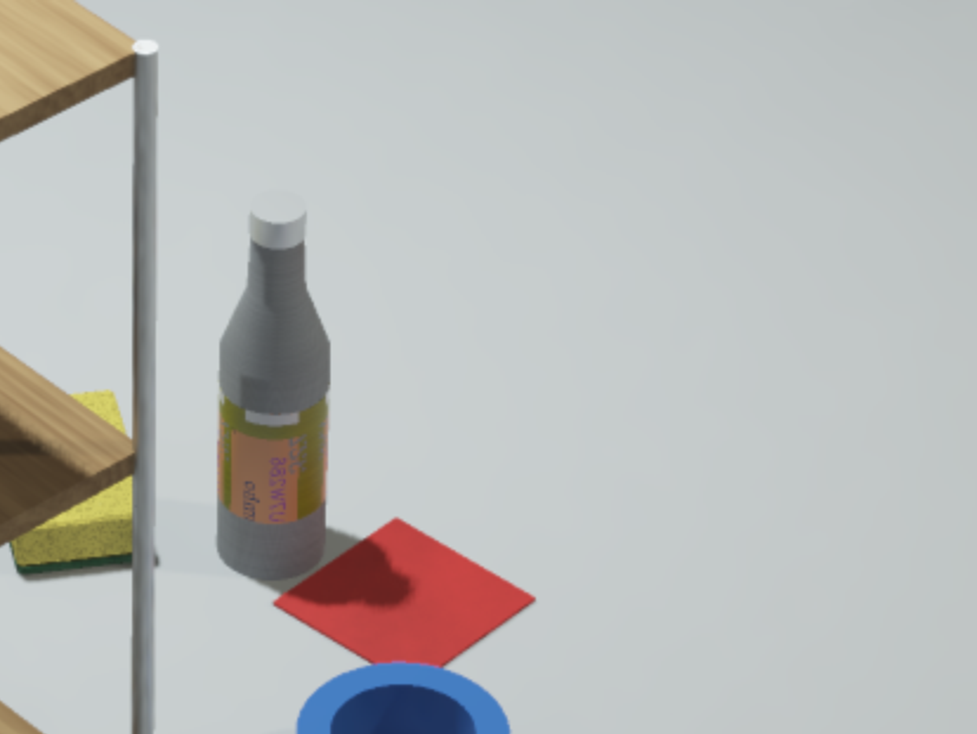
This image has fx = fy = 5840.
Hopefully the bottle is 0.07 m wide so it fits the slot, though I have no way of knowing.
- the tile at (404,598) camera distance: 3.19 m
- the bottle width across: 0.06 m
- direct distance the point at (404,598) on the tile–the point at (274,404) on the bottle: 0.14 m
